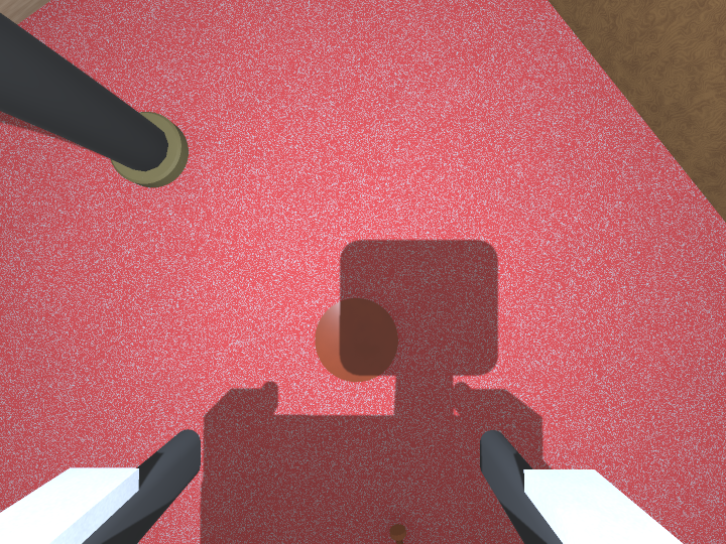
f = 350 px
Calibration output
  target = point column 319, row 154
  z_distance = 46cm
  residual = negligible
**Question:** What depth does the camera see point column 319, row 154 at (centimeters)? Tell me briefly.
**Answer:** The range from the camera to point column 319, row 154 is 46 cm.

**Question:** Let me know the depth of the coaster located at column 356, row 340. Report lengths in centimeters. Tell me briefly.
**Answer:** The range from the camera to the coaster located at column 356, row 340 is 44.5 cm.

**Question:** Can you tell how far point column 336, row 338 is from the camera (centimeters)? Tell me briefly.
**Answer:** The distance from the camera to point column 336, row 338 is 44.5 cm.

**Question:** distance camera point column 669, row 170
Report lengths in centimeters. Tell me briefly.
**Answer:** The distance from the camera to point column 669, row 170 is 44.9 cm.

